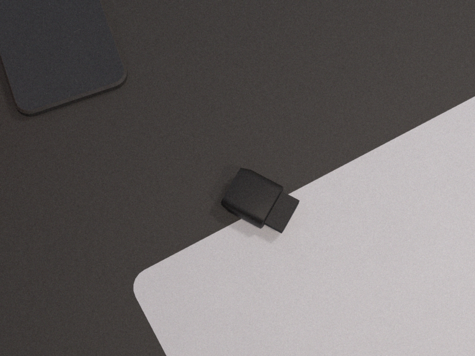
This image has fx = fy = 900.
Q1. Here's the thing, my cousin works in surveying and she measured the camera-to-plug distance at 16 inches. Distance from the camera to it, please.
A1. 16 inches

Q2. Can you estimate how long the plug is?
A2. 1.2 inches

